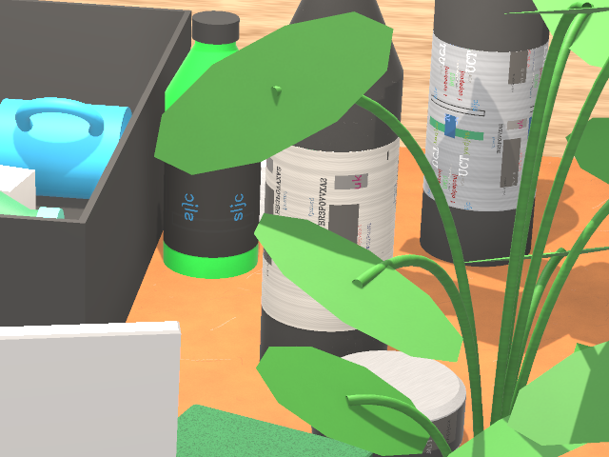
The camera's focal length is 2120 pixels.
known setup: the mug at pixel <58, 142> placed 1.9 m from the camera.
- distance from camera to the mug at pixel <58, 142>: 1.9 m
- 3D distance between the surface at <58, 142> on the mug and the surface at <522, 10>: 0.438 m
